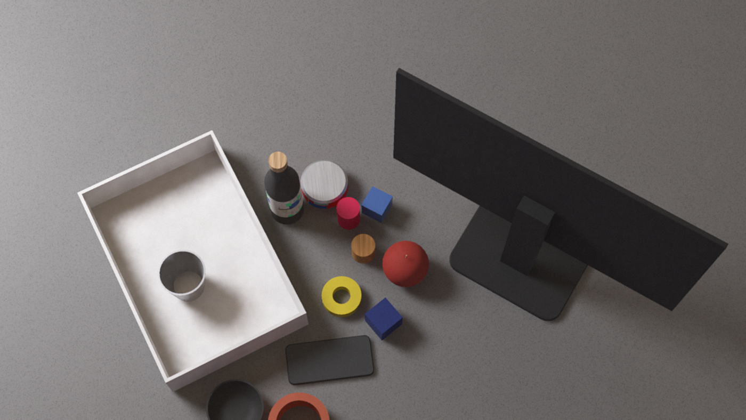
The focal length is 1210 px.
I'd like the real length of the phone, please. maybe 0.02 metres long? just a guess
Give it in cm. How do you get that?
Distance from the camera ~ 208.4 cm
Opposite edges: (286, 365), (372, 354)
Size in pixels = sqrt((372 - 286)**2 + (365 - 354)**2) = 87 px
Physical size = distance from the camera * size in pixels / focal length = 208.4 * 87 / 1210 = 15.0 cm
